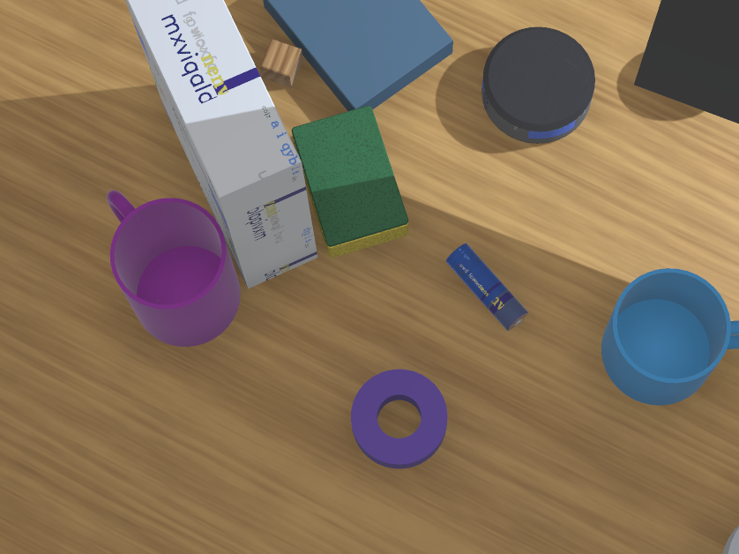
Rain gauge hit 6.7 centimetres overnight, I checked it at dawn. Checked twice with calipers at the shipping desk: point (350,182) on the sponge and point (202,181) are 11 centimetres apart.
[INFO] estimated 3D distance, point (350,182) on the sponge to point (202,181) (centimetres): 11
